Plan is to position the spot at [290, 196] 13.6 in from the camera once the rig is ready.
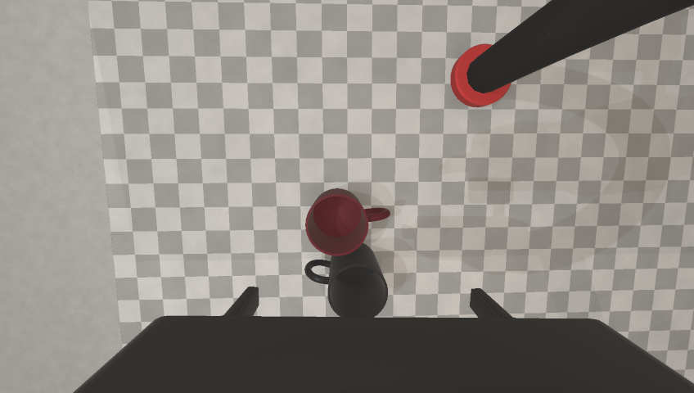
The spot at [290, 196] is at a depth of 17.7 in.
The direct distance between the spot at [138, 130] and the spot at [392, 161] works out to 15.8 in.
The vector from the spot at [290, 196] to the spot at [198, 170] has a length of 5.9 in.
